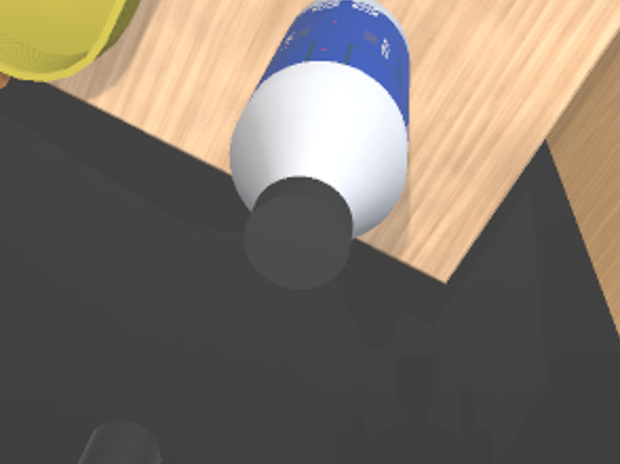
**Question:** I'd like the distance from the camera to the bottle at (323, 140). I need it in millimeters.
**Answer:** About 262mm.

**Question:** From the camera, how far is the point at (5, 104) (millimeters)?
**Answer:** It's roughly 1215mm from the lens.

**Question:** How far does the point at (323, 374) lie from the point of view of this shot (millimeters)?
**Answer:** It's roughly 1360mm from the lens.

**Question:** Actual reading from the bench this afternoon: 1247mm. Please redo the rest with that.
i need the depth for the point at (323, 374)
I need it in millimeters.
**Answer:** 1247mm.

